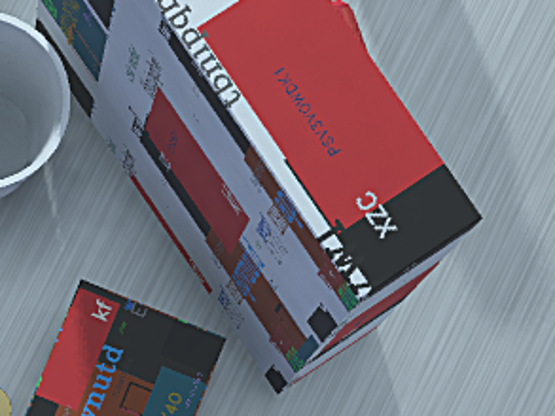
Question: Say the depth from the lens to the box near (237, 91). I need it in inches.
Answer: 45.2 inches.

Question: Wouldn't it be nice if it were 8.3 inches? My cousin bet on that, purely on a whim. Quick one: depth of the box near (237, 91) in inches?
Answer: 45.2 inches.

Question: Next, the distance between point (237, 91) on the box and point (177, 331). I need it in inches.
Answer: 9 inches.

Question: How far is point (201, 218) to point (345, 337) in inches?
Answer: 3.1 inches.

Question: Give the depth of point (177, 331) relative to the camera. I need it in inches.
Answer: 53.3 inches.

